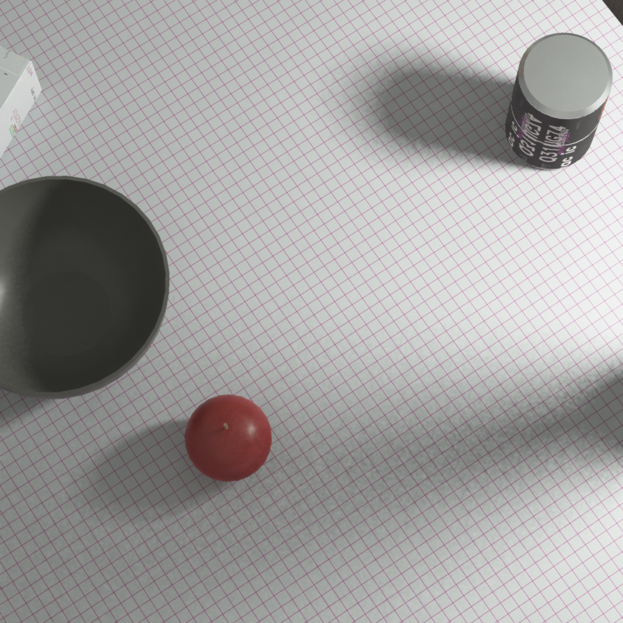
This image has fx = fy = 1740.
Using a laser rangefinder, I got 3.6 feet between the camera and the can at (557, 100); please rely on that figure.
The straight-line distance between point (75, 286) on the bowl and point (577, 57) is 1.2 feet.
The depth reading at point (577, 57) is 3.6 feet.
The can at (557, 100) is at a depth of 3.6 feet.
